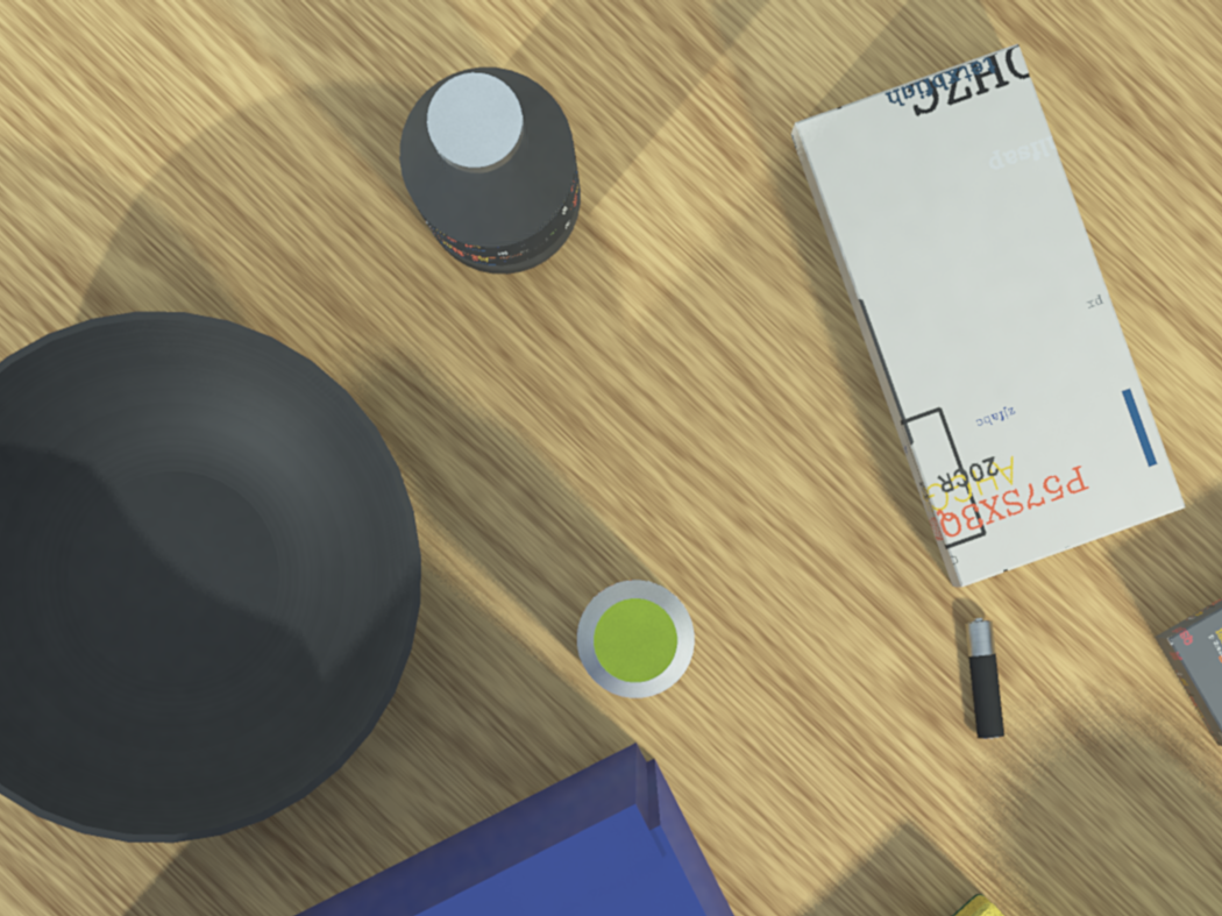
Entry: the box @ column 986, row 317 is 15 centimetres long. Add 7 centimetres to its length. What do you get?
22 centimetres
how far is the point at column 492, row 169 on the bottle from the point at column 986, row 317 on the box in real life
20.8 centimetres
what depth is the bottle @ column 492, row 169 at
96.1 centimetres
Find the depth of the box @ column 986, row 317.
110.7 centimetres
